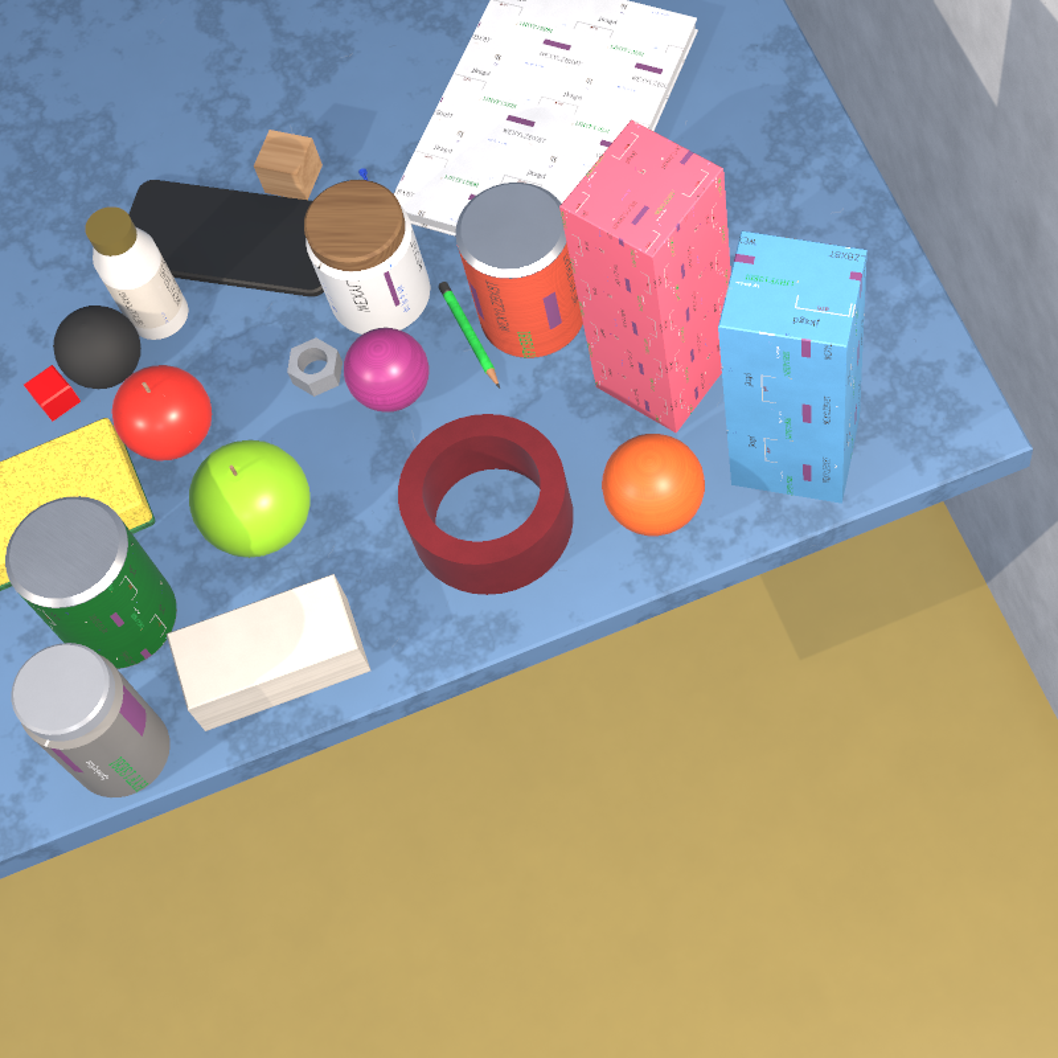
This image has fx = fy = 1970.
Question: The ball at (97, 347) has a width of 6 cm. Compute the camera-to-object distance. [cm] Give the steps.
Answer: Actual span ≈ 6.0 cm (given)
Endpoints: (53, 347), (140, 347)
Span in pixels = 140 - 53 = 87 px
Depth = focal length × actual span / span in pixels = 1970 × 6.0 / 87 = 135.9 cm
